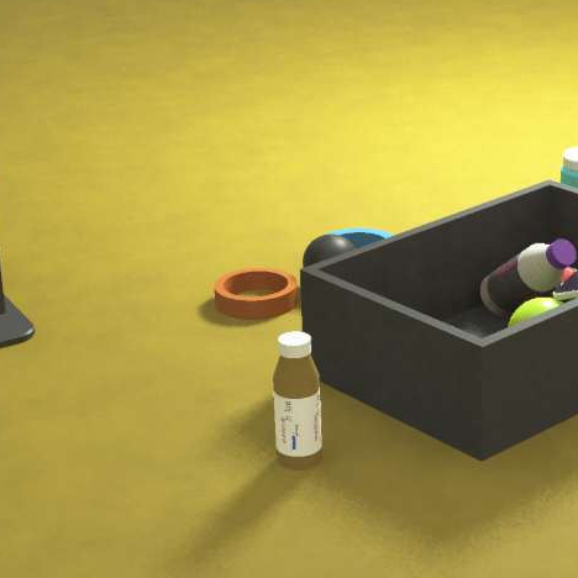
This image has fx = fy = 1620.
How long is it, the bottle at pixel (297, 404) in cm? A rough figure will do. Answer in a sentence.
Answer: The span of the bottle at pixel (297, 404) along its longest direction is 13 cm.
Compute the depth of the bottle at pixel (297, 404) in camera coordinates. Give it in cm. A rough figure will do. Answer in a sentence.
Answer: The bottle at pixel (297, 404) has a depth from the camera of 150 cm.
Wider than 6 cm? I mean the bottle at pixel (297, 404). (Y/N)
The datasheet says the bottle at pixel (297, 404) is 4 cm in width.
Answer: N
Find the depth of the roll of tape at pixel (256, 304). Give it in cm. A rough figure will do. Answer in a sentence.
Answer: The roll of tape at pixel (256, 304) is at a depth of 178 cm.
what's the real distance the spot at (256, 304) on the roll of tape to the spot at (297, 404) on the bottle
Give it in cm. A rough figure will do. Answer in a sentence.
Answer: As the crow flies, the spot at (256, 304) on the roll of tape to the spot at (297, 404) on the bottle is 34 cm.
